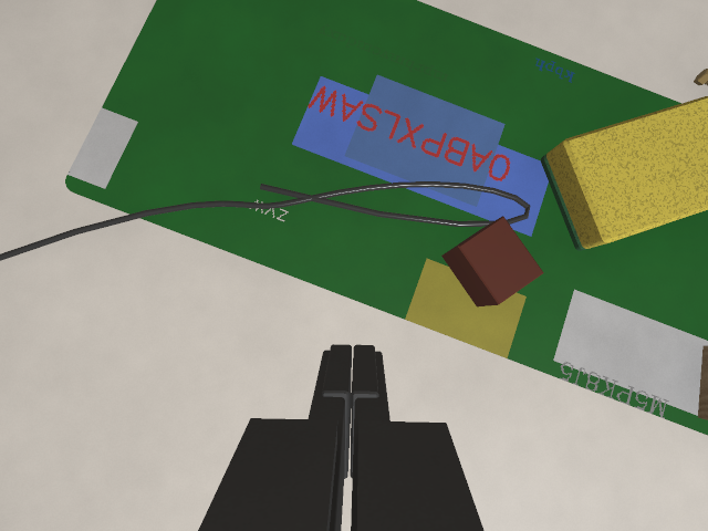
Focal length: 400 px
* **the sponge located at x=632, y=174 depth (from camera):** 22.9 cm
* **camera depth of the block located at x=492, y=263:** 21.2 cm
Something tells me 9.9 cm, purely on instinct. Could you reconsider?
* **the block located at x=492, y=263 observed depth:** 21.2 cm
